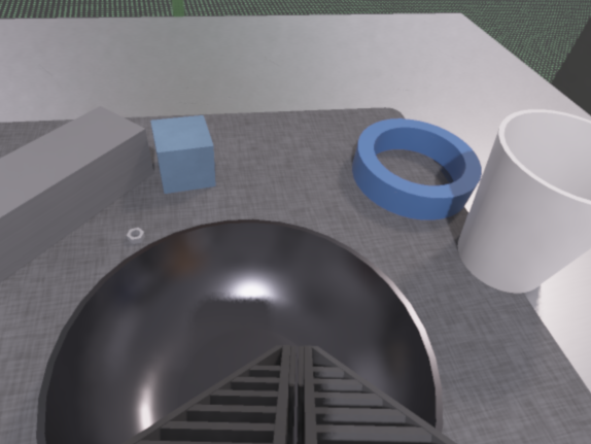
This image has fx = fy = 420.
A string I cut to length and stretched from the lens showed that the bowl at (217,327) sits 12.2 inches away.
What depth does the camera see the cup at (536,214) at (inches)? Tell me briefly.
In camera coordinates, the cup at (536,214) has a depth of 11.5 inches.
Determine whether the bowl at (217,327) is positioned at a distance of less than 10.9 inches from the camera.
No.
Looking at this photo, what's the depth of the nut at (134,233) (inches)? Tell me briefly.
Seen from the camera, the nut at (134,233) lies at a depth of 14.4 inches.
